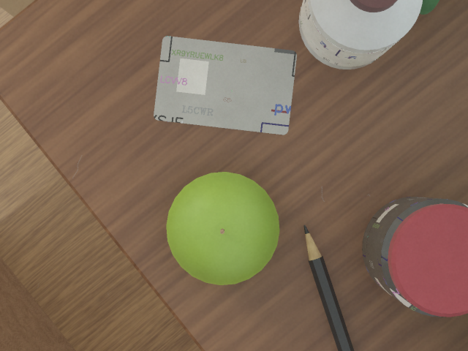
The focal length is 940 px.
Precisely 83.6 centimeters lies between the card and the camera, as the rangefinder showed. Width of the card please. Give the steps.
Depth = 83.6 cm (given)
Edge pixels: (220, 127), (230, 43)
Size in pixels = √((230 - 220)² + (127 - 43)²) = 85 px
True size = depth · size in pixels / focal length = 83.6 · 85 / 940 = 7.6 cm
